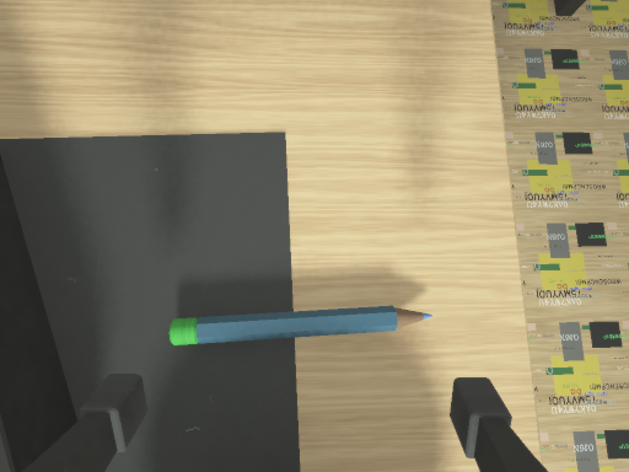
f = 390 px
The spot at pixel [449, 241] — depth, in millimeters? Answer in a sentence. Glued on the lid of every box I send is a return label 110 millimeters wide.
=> It's 179 millimeters away.
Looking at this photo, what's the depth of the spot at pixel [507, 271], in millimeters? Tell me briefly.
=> 178 millimeters from the camera.
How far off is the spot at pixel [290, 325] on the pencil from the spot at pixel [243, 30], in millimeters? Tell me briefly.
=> 144 millimeters or so.
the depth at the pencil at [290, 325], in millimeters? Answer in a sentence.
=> The camera is 158 millimeters from the pencil at [290, 325].
